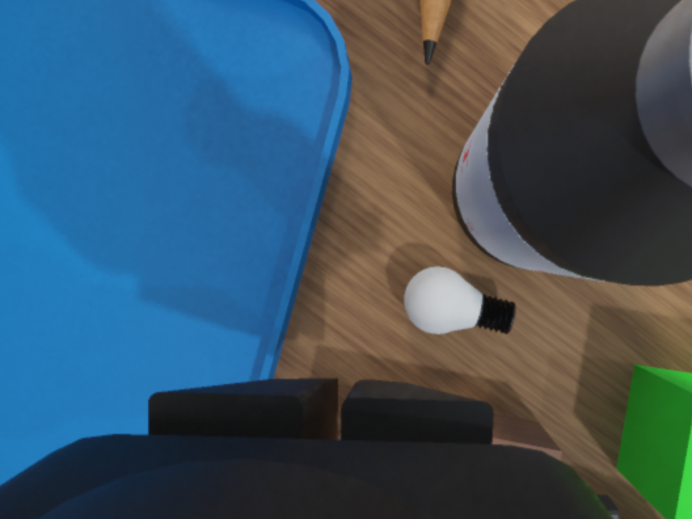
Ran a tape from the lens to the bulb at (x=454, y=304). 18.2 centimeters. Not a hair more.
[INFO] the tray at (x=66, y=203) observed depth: 22 centimeters
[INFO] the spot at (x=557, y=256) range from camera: 10.5 centimeters
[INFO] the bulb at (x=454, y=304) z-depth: 18.2 centimeters
